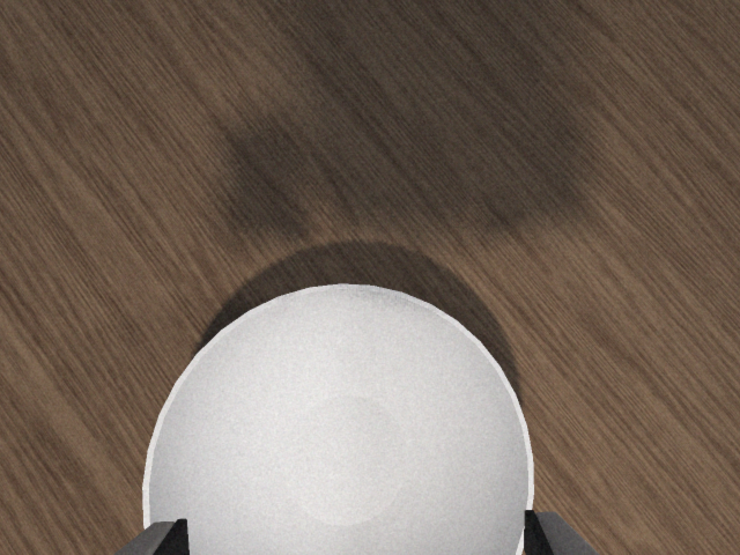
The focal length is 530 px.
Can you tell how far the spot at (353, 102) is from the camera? 412 millimeters
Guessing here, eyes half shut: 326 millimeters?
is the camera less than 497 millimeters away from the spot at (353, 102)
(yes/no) yes
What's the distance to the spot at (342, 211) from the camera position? 391 millimeters
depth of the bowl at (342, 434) 349 millimeters
